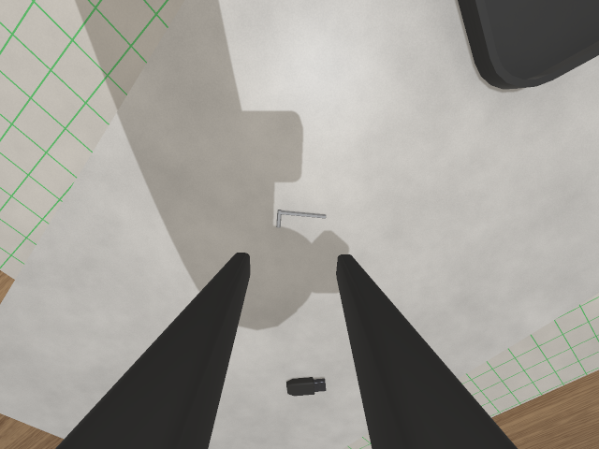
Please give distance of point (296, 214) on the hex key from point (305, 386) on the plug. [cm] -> Roughly 17.4 cm in a straight line.
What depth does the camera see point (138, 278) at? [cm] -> Roughly 20.8 cm.
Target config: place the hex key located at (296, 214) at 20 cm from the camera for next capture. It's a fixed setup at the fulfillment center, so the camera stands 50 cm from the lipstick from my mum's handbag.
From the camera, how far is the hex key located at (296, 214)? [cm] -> 18.6 cm, roughly.
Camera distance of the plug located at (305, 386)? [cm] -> Estimated at 25 cm.
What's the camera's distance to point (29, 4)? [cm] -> It's about 14.1 cm away.
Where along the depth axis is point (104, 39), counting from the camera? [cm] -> It's 14.8 cm away.
